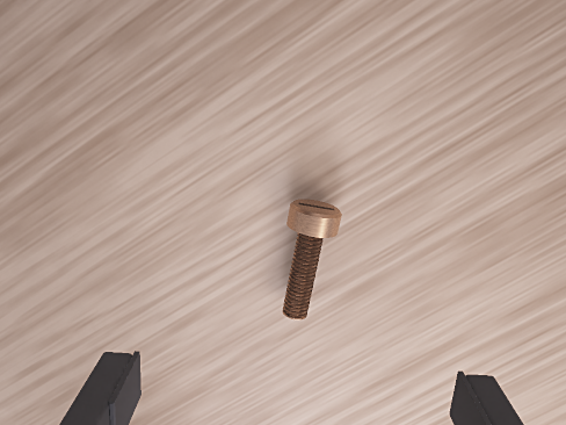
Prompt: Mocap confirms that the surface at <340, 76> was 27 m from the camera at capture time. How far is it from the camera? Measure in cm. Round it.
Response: Roughly 27 centimeters. The 27 m figure must have the wrong number or unit.

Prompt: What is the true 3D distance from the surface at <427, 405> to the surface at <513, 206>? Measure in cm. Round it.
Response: about 15 centimeters

